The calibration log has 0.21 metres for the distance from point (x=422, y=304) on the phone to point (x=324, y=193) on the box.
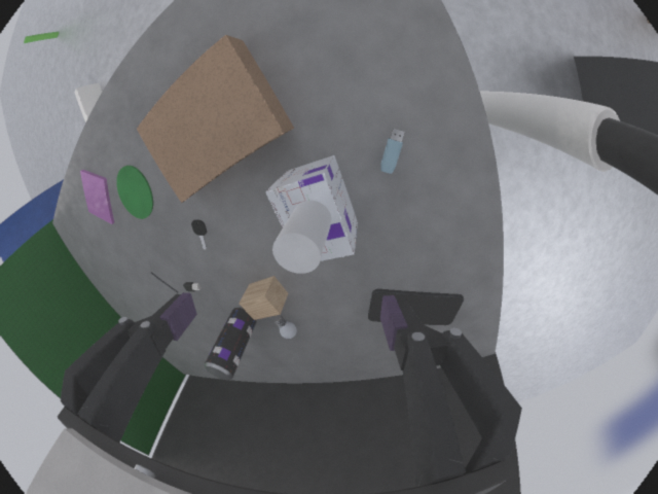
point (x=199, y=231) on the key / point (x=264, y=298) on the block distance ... 0.13 metres.
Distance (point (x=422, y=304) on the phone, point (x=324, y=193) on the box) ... 0.21 metres.
